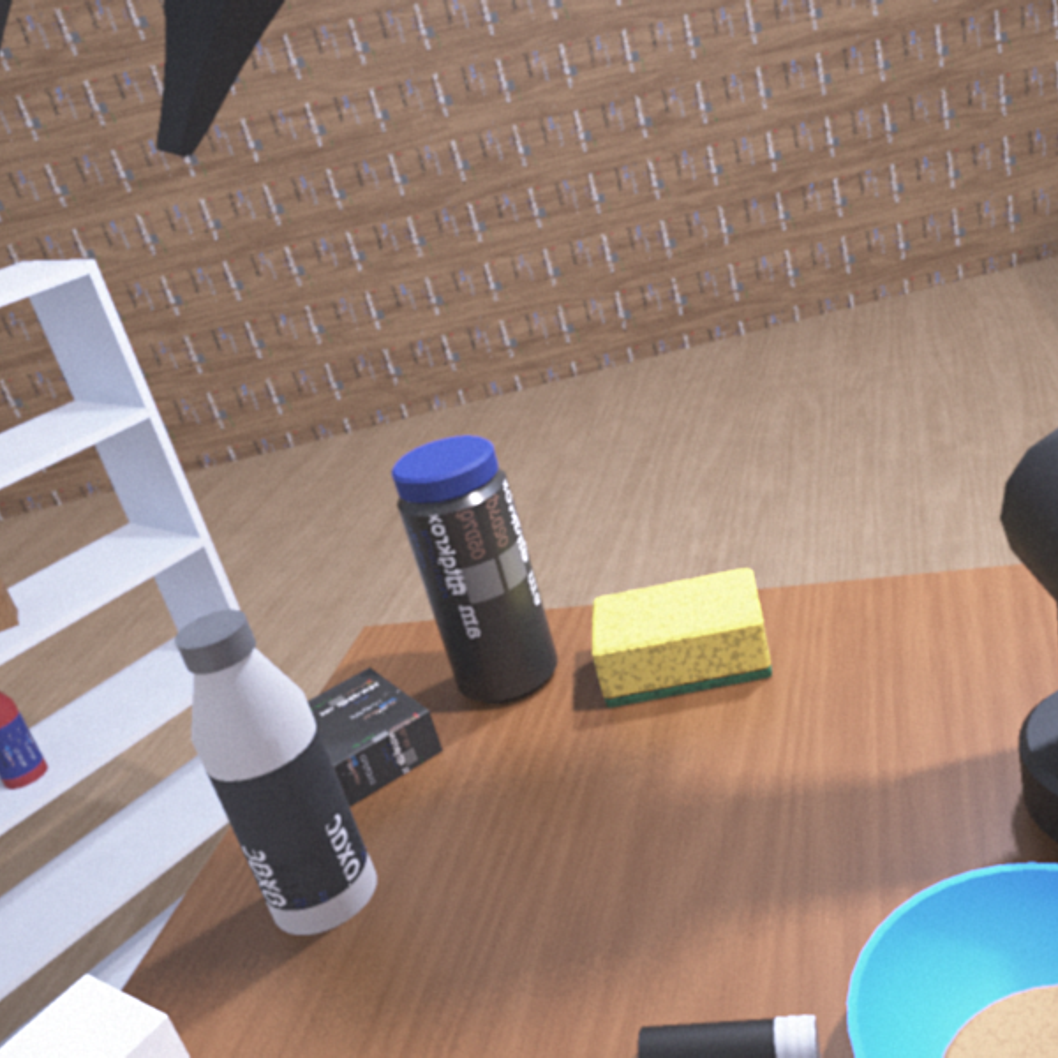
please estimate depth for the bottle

52.3 cm

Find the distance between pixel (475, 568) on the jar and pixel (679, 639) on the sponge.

11.6 cm

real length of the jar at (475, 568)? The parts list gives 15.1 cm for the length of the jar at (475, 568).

15.1 cm

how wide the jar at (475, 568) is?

5.8 cm

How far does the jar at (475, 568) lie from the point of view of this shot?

65.2 cm

